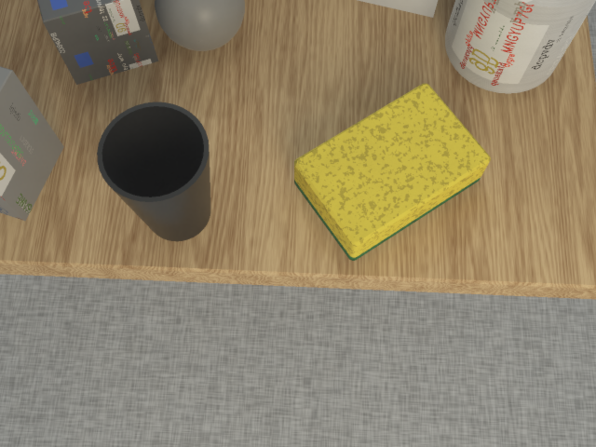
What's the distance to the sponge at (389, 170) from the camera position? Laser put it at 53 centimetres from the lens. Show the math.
Depth = 53.0 cm (as stated)
Answer: 53.0 cm
